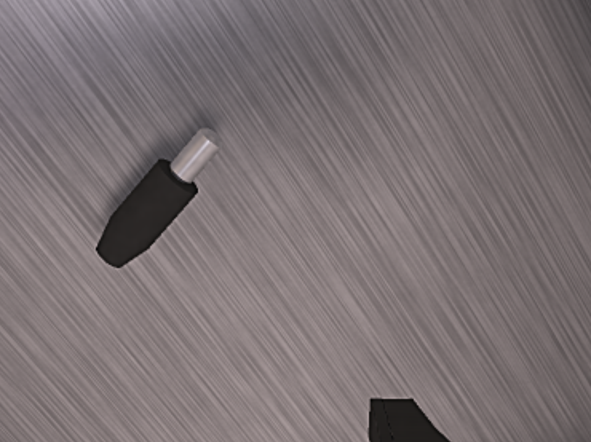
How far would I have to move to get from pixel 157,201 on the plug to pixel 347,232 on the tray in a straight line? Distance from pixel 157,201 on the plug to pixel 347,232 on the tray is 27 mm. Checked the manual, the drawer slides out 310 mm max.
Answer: 27 mm
